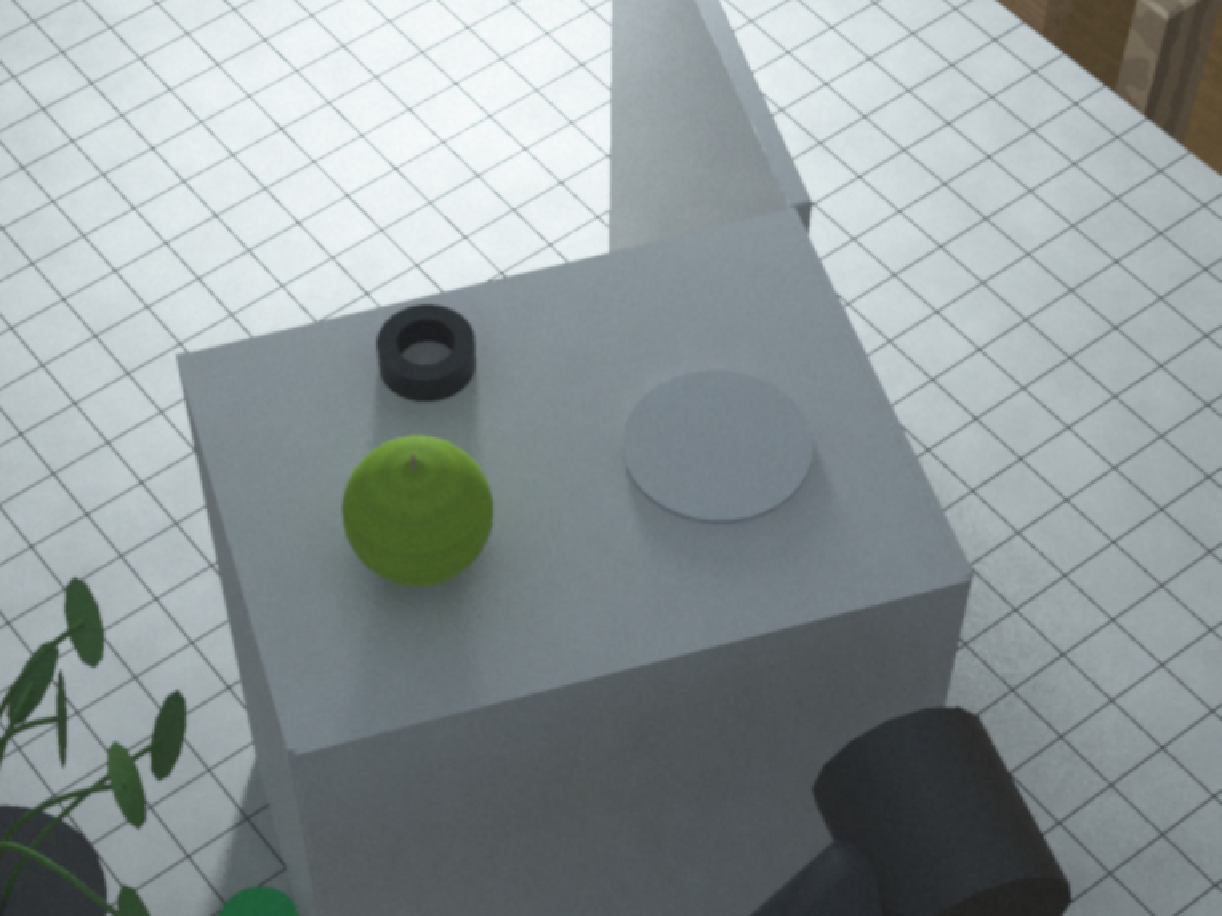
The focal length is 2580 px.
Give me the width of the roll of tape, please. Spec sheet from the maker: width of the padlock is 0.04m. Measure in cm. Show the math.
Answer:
Depth ≈ 140.0 cm
Opposite edges: (377, 353), (474, 353)
Apparent span = 474 - 377 = 97 px
Actual span = depth * apparent span / focal length = 140.0 * 97 / 2580 = 5.3 cm
